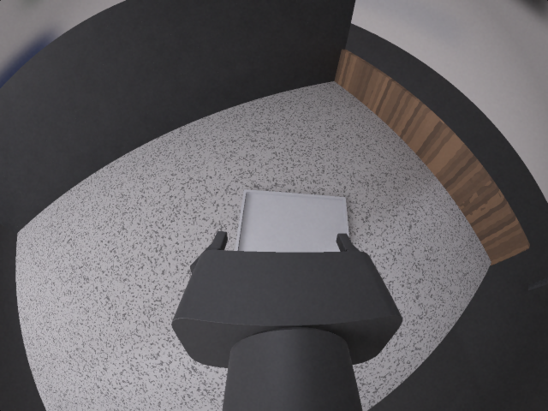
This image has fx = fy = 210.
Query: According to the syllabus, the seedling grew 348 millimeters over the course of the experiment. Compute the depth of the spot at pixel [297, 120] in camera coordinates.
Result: Its depth is about 657 millimeters.
